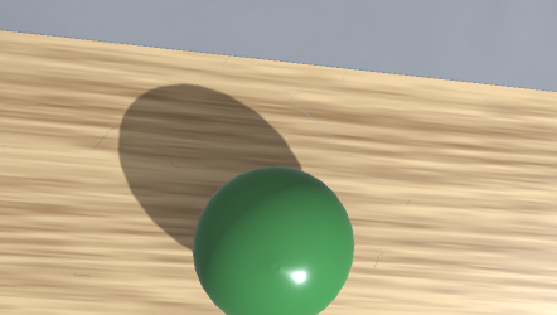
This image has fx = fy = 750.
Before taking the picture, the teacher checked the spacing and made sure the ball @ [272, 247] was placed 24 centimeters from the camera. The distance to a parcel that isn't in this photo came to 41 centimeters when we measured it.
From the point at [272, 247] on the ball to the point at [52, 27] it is 12 centimeters.
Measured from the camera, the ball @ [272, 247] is 24 centimeters away.
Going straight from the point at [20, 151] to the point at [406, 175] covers 14 centimeters.
